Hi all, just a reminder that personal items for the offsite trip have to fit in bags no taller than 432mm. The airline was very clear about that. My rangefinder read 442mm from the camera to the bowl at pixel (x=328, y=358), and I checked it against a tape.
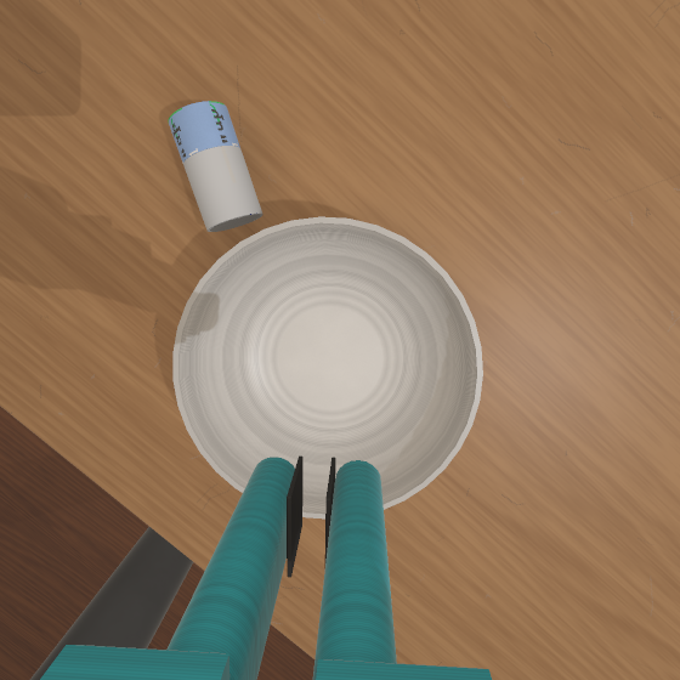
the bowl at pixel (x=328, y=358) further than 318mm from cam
yes
